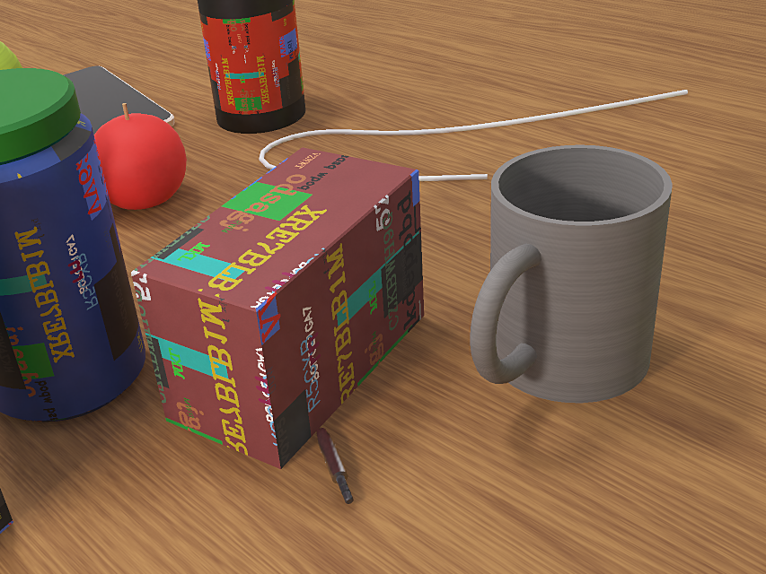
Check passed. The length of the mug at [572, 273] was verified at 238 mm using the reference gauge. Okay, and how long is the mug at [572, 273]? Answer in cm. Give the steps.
Physical size ~ 23.8 cm, as given
There's nothing to calculate: the length is 23.8 cm.
